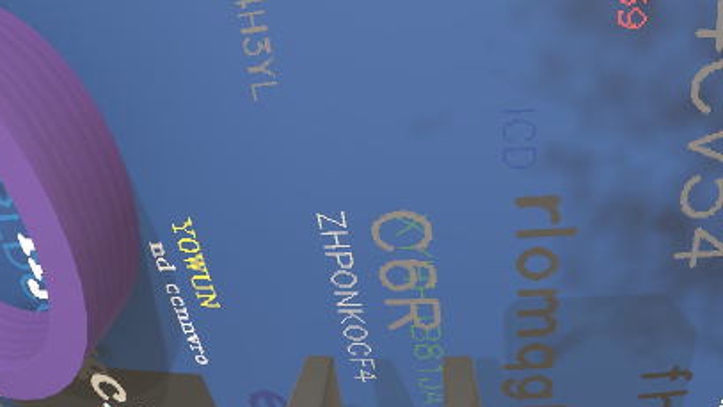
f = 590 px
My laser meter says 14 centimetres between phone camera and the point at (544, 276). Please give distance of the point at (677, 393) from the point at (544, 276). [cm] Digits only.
6.4
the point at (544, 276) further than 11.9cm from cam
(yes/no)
Yes.
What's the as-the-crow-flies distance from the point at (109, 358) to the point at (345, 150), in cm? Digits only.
11.7
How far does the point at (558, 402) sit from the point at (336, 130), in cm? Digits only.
10.3
